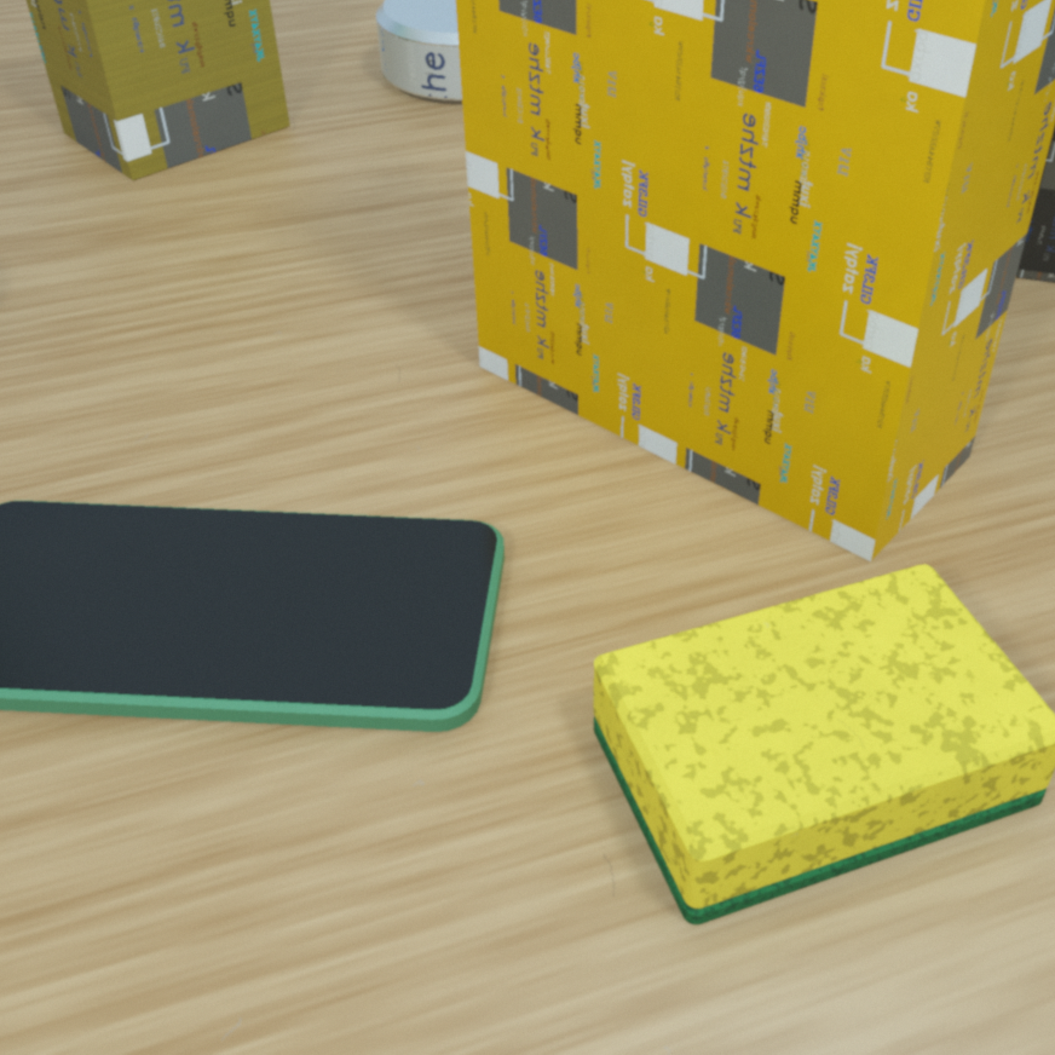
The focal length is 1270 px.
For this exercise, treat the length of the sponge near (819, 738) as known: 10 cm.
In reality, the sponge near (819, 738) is 7 cm wide.
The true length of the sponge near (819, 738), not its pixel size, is 10 cm.
